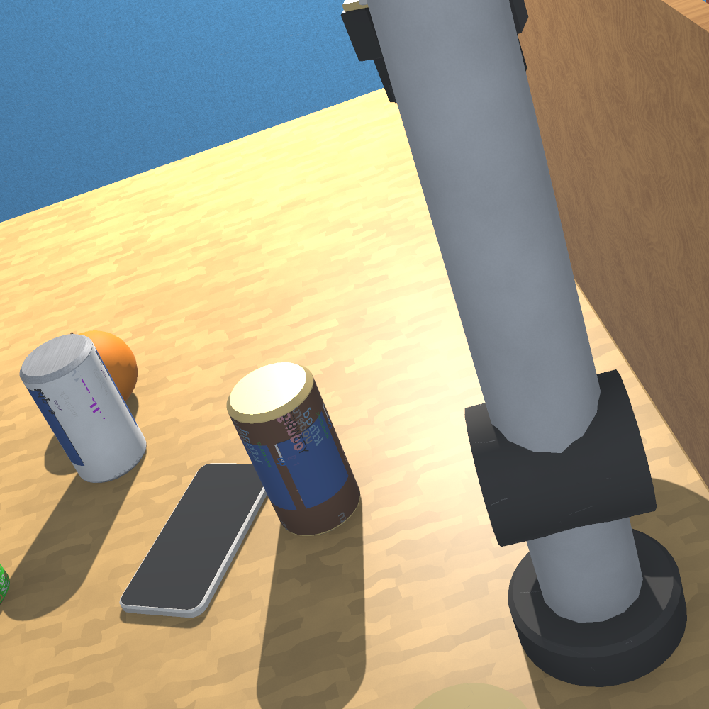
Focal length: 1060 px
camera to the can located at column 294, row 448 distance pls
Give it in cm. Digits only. 75.1
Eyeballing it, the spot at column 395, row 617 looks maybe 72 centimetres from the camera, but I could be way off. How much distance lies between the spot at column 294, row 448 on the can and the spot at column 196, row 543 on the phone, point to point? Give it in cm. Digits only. 13.5
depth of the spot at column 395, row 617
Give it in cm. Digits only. 71.4
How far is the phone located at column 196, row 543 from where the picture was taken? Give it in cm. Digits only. 82.5
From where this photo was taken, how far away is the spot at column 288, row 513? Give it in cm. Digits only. 79
